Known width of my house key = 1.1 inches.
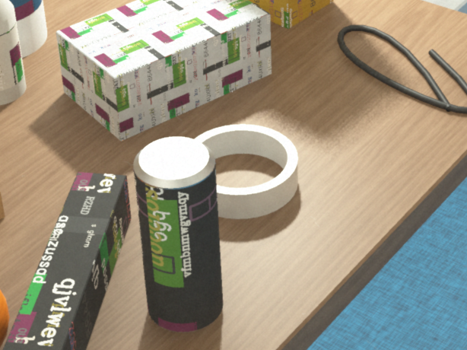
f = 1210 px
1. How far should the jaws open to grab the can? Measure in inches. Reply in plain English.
About 2 inches.
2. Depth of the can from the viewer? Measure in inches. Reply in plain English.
I'd say 30.7 inches.
